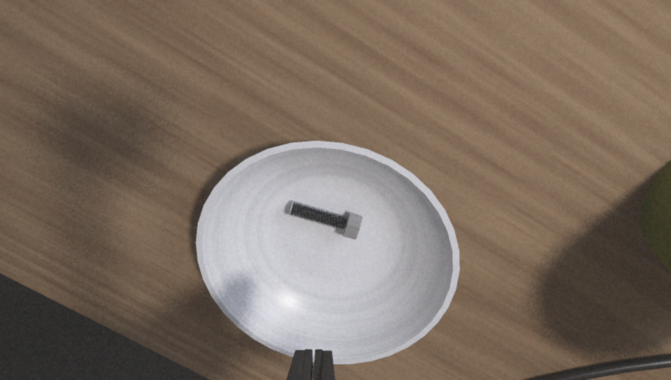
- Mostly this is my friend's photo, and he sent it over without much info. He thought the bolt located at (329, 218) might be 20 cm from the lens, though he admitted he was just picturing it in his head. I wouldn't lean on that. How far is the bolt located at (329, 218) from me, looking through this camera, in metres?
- Its depth is about 0.237 metres.
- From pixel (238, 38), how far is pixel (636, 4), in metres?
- The distance is about 0.168 metres.
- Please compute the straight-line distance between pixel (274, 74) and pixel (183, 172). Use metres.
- I get 0.074 metres.
